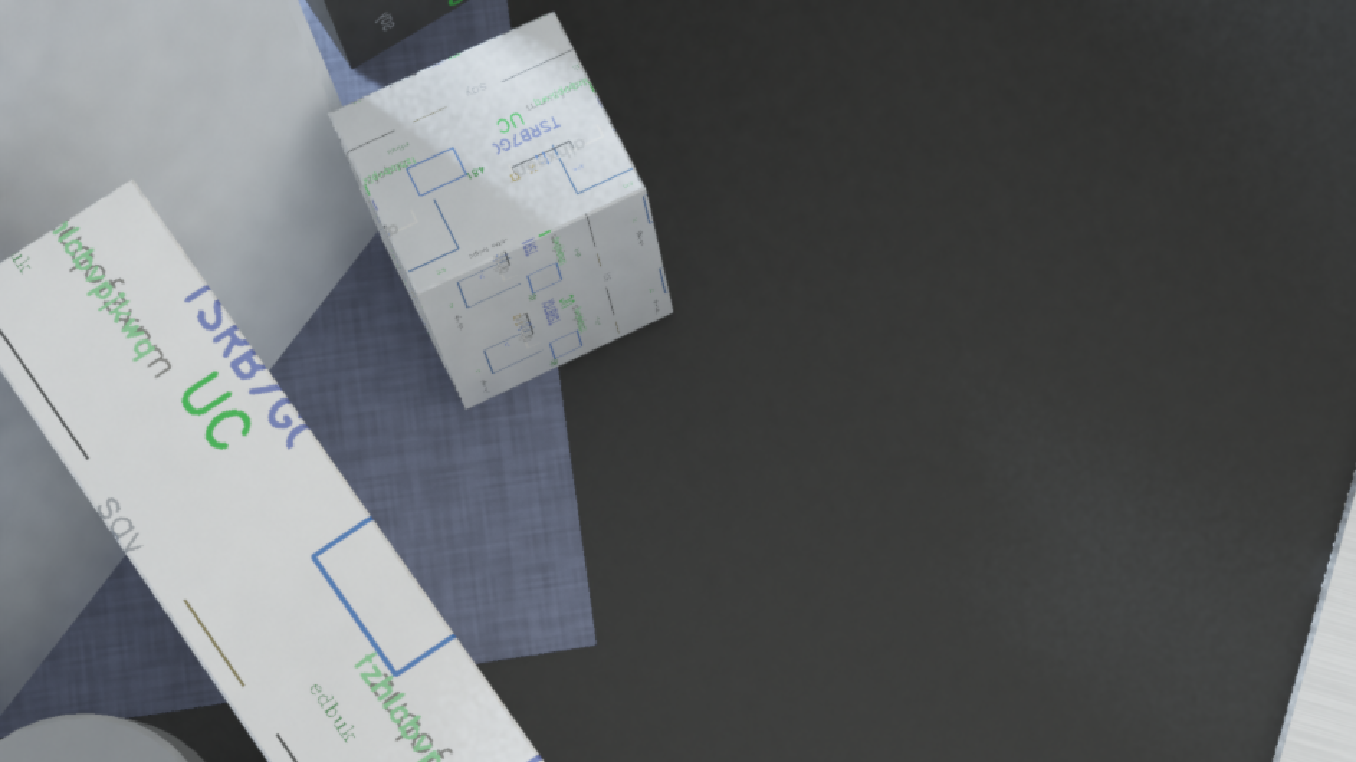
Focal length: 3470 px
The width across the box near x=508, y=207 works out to 7.9 cm.
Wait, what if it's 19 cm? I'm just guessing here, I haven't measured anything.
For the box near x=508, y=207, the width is 7.9 cm.
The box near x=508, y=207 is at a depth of 106.9 cm.
